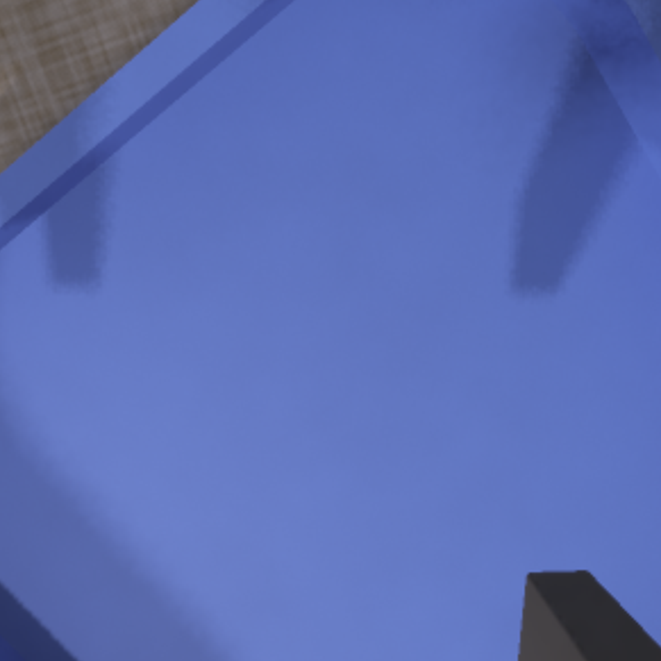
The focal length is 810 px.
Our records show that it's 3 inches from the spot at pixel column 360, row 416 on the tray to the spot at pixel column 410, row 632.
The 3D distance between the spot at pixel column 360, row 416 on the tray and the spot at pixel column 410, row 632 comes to 3 inches.
